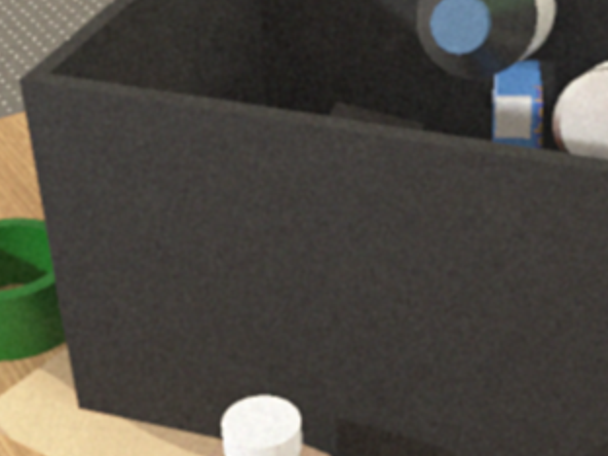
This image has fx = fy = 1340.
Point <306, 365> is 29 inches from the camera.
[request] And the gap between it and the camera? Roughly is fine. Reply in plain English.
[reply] Point <306, 365> is at a depth of 29 inches.
